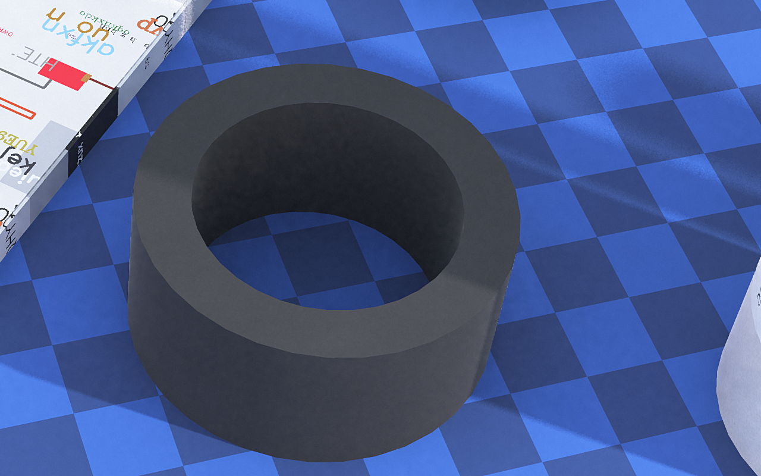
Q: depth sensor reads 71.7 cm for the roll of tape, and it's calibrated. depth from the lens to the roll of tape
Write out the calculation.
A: Depth = 71.7 cm (given)
Answer: 71.7 cm
